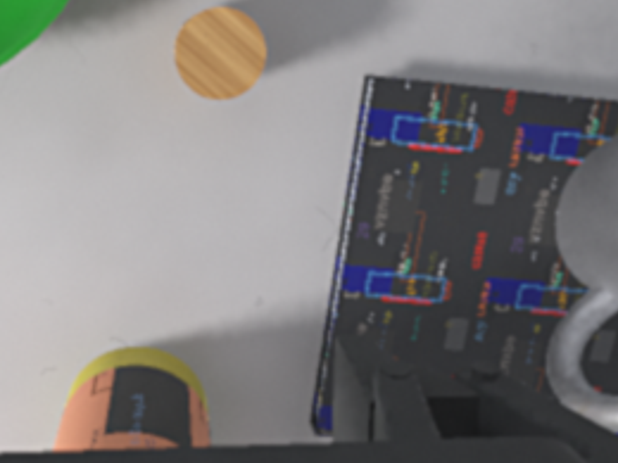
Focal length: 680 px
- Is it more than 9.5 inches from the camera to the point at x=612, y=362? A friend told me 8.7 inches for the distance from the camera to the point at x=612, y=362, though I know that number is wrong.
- Yes
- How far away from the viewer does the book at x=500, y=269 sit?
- Roughly 10.4 inches
